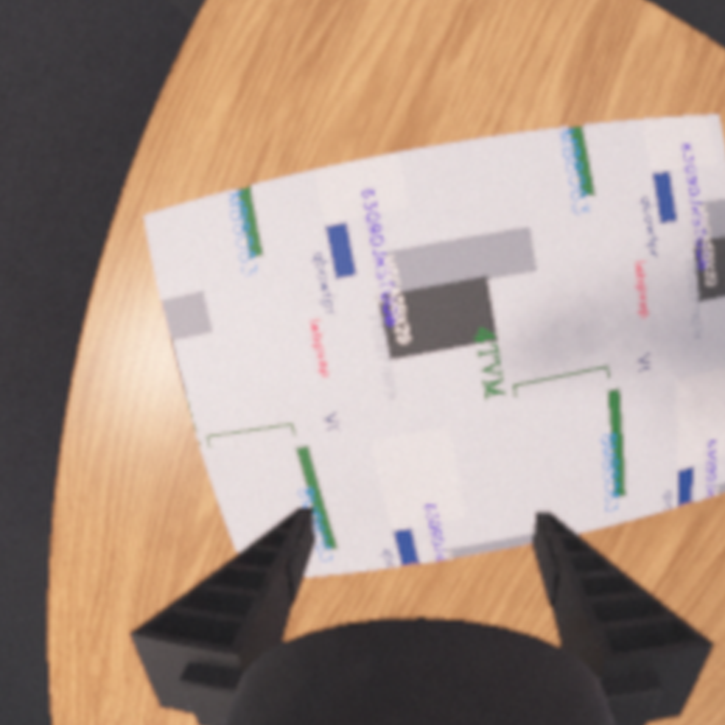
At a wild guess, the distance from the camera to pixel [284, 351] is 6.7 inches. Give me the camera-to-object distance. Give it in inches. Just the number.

10

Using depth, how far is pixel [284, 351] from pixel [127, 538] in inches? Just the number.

6.4

